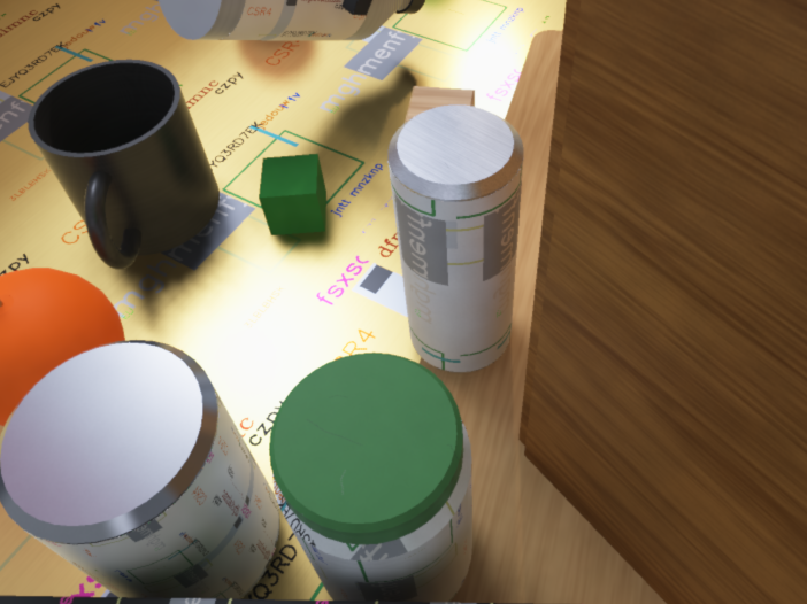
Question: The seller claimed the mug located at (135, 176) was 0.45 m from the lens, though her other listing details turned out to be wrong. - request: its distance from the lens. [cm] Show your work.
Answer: Physical size ~ 7.7 cm
Endpoints: (62, 186), (195, 129)
Size in the image = sqrt((195 - 62)**2 + (186 - 129)**2) = 145 px
Focal length ~ 740 px
Distance from the camera = focal length * physical size / size in the image = 740 * 7.7 / 145 = 39.3 cm
